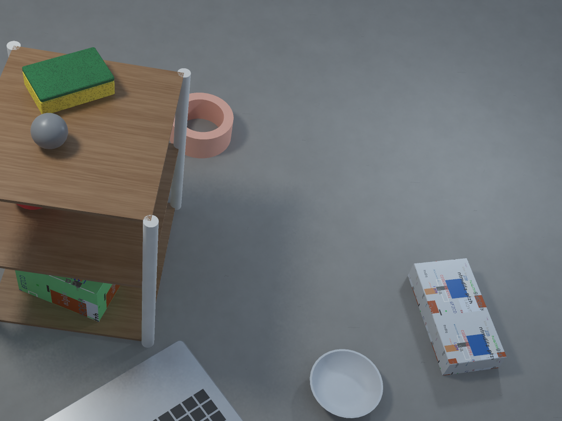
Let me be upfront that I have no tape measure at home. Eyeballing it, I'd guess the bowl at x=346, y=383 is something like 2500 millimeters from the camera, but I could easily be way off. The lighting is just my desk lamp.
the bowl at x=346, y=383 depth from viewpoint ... 1160 millimeters.
